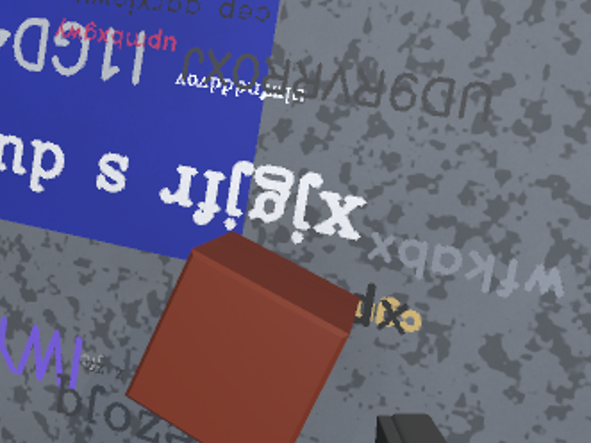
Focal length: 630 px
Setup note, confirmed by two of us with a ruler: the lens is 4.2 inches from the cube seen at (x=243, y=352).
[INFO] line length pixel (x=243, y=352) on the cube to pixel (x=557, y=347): 2.4 inches.
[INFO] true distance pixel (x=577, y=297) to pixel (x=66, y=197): 4.2 inches.
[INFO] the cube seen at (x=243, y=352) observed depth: 4.2 inches.
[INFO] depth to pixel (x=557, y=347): 5 inches.
